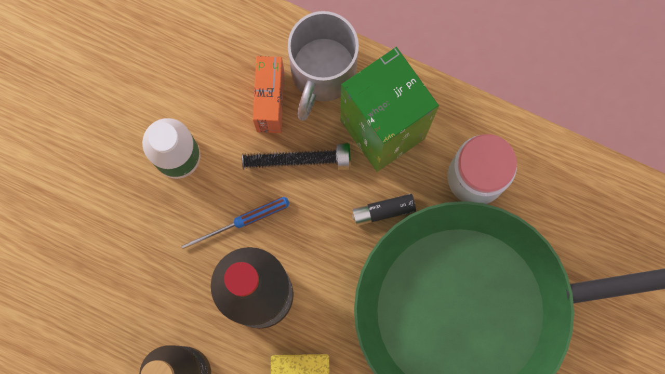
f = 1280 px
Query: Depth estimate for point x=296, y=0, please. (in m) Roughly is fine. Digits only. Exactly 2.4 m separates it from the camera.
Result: 2.4
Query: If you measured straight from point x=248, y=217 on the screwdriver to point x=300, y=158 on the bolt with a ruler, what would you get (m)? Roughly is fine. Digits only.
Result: 0.1
